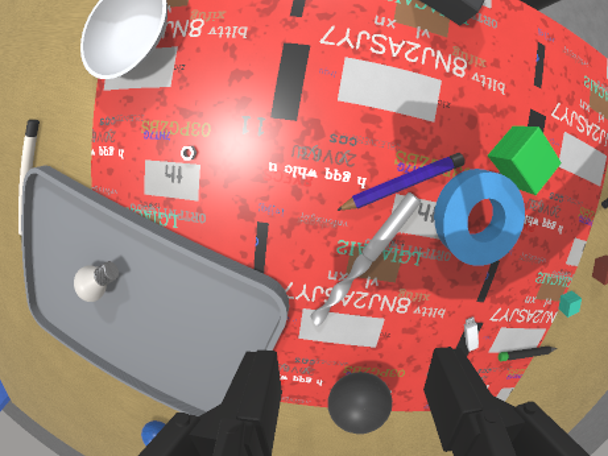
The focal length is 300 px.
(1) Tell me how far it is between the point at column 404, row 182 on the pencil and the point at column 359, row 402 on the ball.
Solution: 16.8 centimetres
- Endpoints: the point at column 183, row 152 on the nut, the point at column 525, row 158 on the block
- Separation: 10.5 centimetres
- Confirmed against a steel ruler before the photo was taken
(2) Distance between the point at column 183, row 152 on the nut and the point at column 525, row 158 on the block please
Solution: 10.5 centimetres
